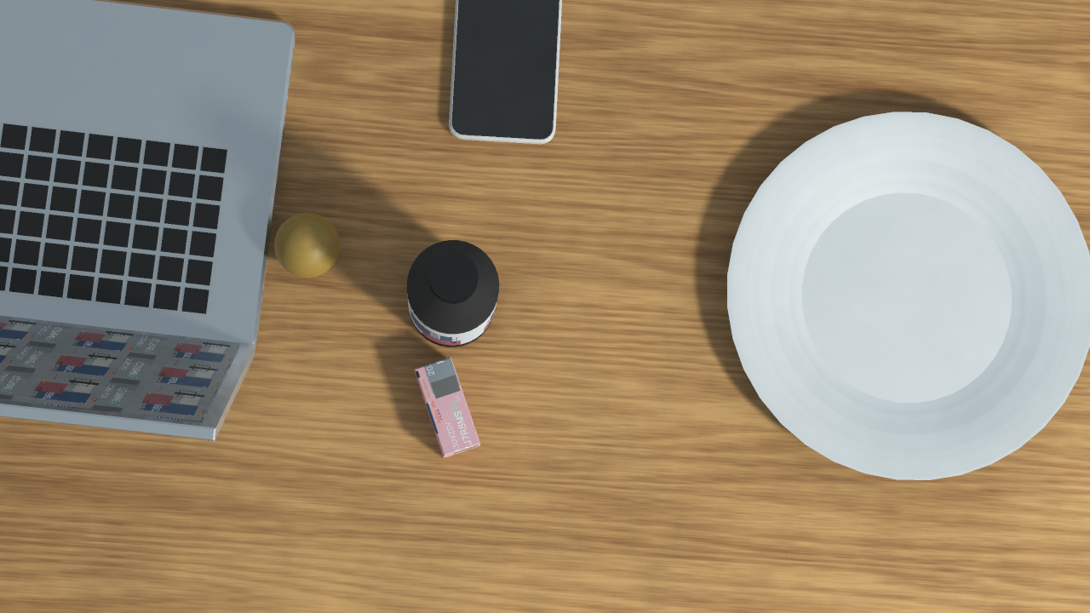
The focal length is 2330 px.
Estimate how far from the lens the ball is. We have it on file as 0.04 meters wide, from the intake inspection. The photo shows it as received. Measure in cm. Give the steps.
Physical size ≈ 4.0 cm (as stated)
Edges: (274, 245), (339, 245)
Apparent size = 339 - 274 = 65 px
Depth = focal length × physical size / apparent size = 2330 × 4.0 / 65 = 143.4 cm
